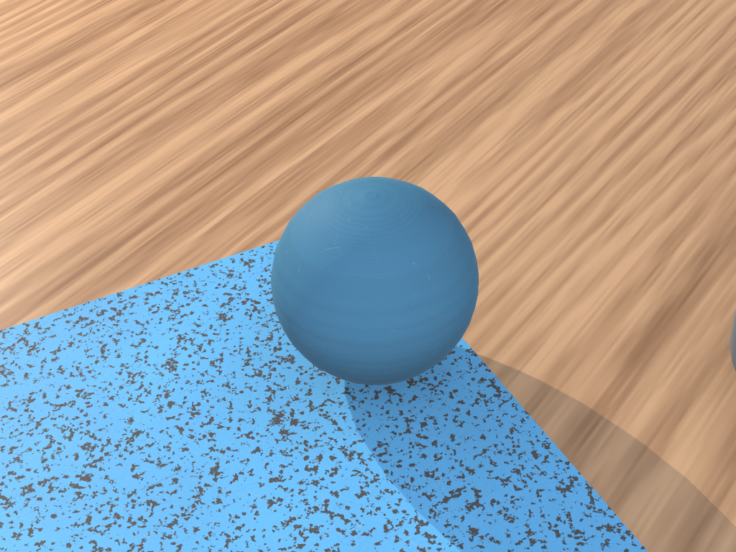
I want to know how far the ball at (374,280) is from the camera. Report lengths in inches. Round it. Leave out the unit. 12
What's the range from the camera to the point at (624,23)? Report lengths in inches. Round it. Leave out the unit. 20
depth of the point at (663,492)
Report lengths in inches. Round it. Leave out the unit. 12
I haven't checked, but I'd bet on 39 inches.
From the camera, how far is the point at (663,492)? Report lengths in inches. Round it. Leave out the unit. 12
